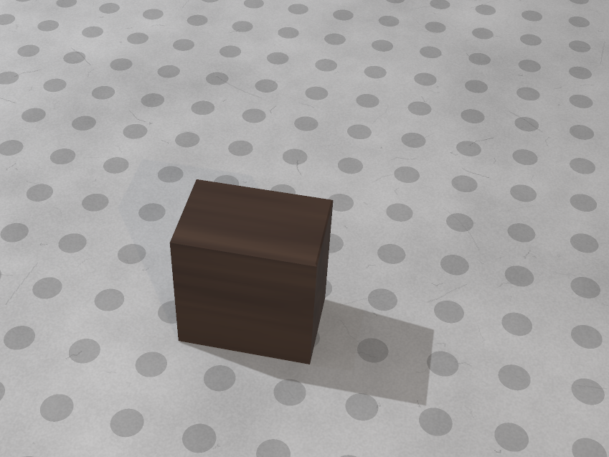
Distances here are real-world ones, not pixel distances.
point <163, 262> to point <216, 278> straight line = 5 cm
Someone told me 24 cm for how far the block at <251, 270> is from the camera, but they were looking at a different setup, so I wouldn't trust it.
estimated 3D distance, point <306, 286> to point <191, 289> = 4 cm
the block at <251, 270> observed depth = 25 cm
